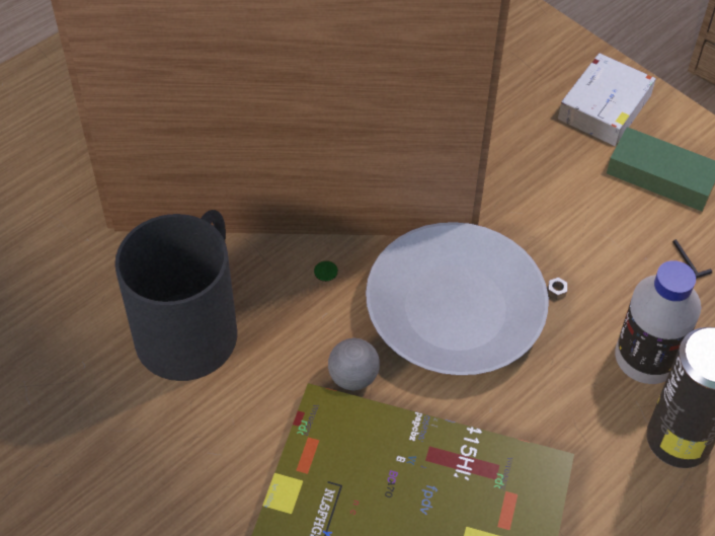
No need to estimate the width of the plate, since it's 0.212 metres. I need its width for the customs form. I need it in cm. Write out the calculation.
Physical span ≈ 21.2 cm (your figure)
So the width is 21.2 cm.
